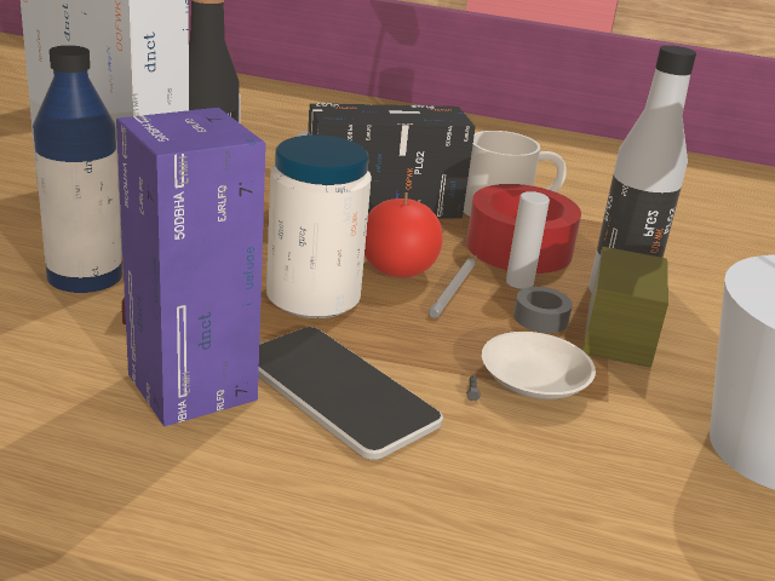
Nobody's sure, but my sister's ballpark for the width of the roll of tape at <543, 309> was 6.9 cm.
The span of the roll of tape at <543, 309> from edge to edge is 4.7 cm.
